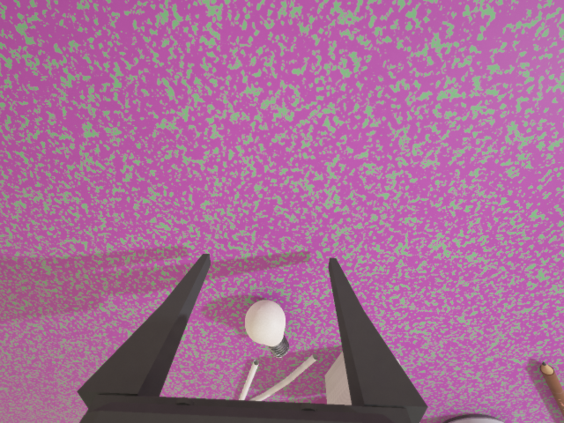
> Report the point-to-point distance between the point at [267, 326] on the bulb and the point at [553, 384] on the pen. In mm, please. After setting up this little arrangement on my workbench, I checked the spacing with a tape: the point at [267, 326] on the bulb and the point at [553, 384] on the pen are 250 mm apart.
250 mm
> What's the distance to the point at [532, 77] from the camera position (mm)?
119 mm
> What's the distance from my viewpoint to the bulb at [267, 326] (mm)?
175 mm
